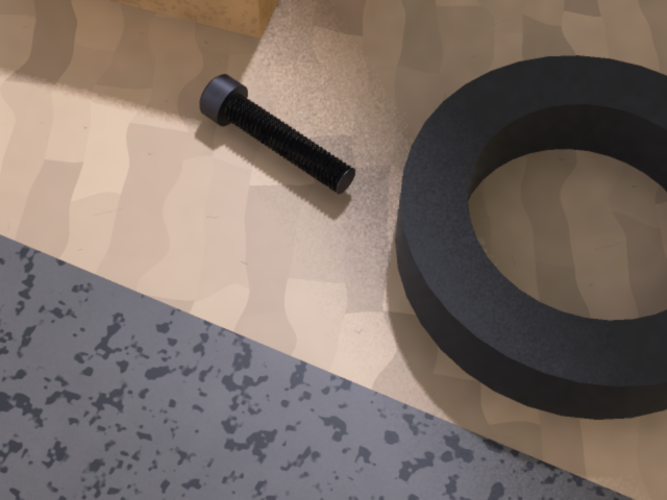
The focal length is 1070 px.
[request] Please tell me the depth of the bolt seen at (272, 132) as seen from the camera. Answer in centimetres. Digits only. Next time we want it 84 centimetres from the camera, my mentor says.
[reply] 34.2
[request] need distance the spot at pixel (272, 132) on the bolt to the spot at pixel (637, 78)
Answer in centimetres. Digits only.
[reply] 11.8
